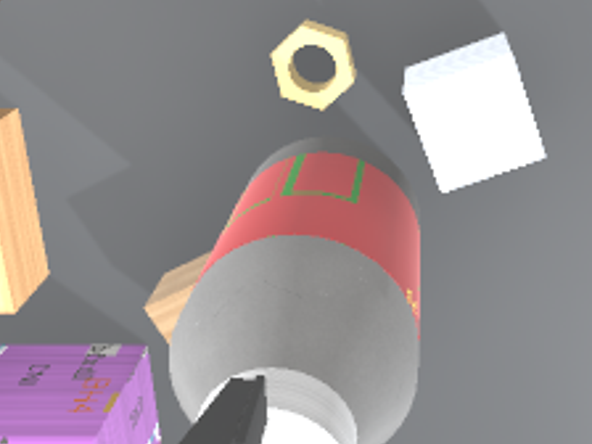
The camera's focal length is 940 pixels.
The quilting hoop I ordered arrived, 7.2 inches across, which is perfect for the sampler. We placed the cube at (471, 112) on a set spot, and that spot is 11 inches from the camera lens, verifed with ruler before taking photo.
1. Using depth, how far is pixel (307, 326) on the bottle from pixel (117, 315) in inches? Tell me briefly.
6.3 inches
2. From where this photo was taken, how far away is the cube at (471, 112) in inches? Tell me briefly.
The answer is 11 inches.
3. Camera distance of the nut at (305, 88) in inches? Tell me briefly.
It's 12.2 inches away.
